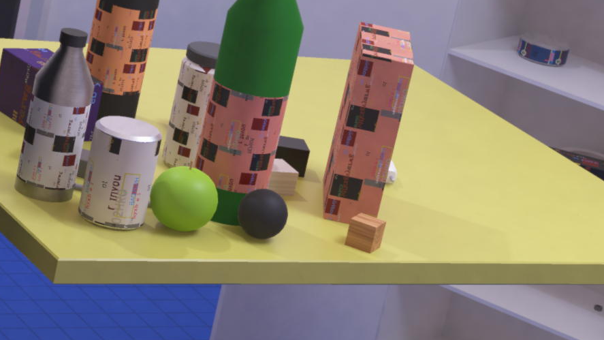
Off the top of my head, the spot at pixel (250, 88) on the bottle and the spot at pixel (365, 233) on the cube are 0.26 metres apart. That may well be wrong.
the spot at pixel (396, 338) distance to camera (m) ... 4.19
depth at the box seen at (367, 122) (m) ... 2.77
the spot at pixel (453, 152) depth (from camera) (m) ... 3.19
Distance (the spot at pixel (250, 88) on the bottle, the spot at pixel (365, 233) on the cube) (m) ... 0.22
